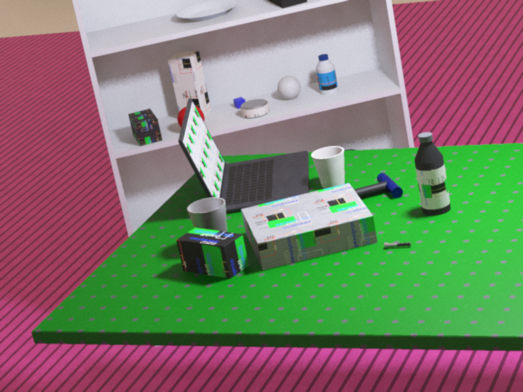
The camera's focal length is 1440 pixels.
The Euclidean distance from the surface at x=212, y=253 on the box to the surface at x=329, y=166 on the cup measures 0.47 metres.
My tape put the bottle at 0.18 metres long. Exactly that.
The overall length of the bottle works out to 0.18 metres.
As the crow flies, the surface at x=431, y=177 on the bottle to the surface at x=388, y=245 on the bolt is 0.19 metres.
